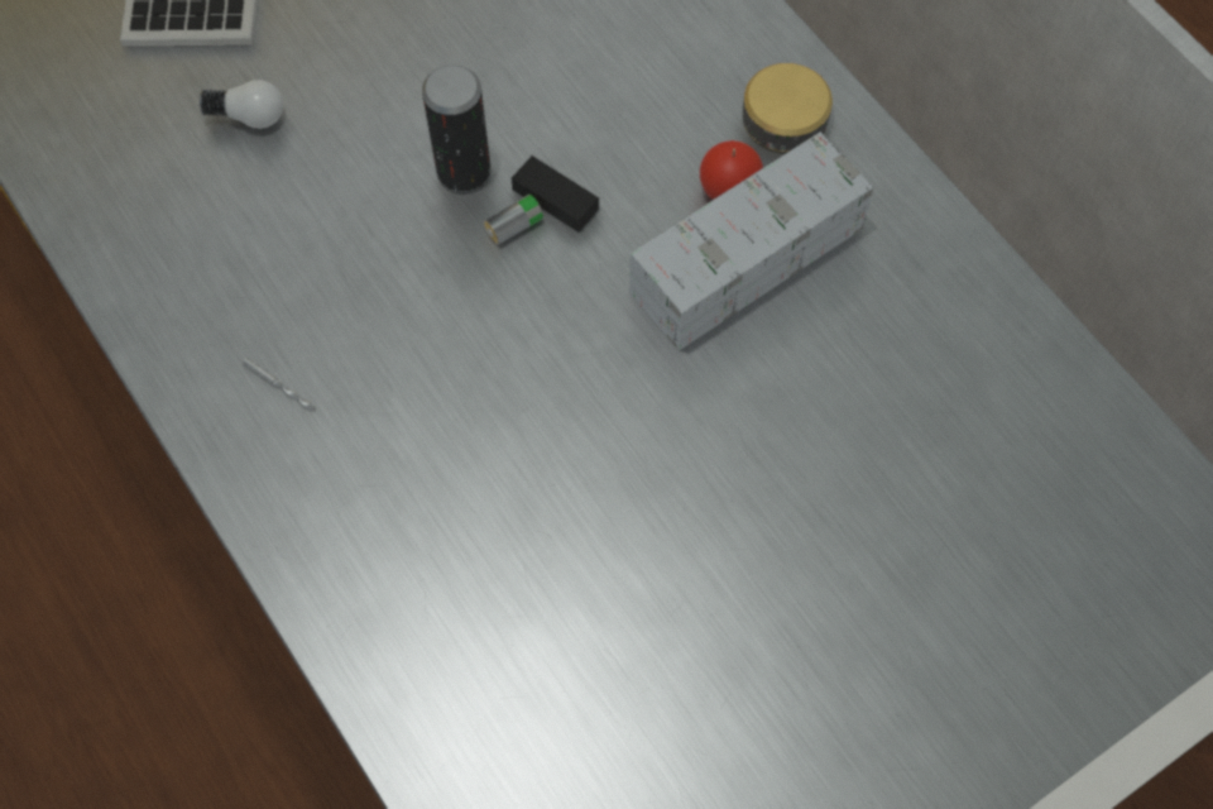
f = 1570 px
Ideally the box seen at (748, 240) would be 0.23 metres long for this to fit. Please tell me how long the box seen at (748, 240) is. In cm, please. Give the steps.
Distance from the camera ≈ 142.7 cm
Endpoints: (643, 309), (855, 169)
Apparent span = √((855 − 643)² + (309 − 169)²) = 254 px
Actual span = distance from the camera × apparent span / focal length = 142.7 × 254 / 1570 = 23.1 cm
